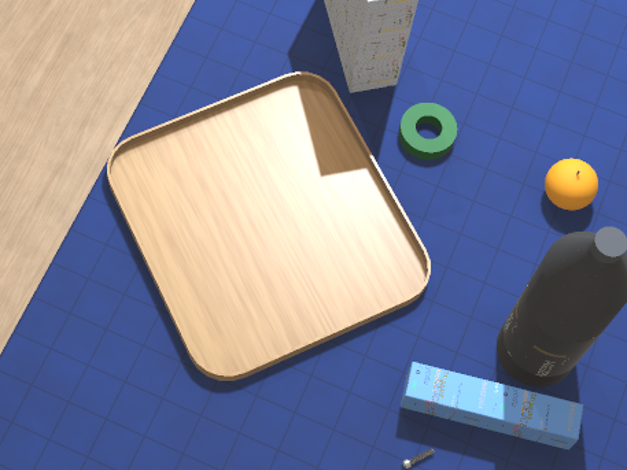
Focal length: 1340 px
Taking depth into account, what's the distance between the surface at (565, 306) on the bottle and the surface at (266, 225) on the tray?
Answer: The distance is about 1.3 feet.
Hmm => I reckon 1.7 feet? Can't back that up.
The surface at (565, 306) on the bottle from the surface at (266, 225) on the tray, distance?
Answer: That's roughly 1.3 feet.
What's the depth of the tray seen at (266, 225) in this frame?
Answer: I'd estimate 5.1 feet.
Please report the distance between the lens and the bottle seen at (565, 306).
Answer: The bottle seen at (565, 306) sits about 4.2 feet away.
